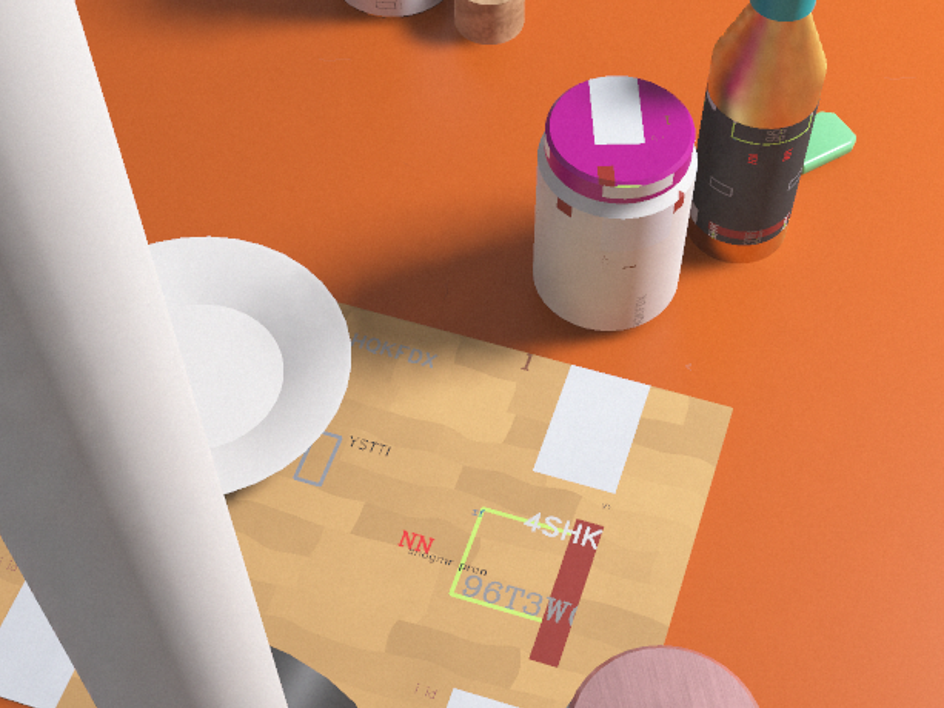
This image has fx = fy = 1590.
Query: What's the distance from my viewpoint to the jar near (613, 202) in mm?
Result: 723 millimeters
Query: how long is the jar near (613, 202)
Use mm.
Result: 126 millimeters
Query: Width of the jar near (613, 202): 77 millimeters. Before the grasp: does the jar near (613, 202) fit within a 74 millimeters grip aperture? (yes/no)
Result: no
